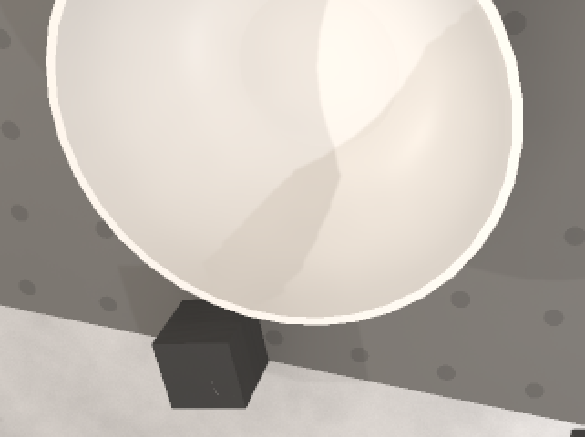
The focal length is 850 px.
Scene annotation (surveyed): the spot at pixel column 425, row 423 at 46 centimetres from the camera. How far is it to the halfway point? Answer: 23 centimetres
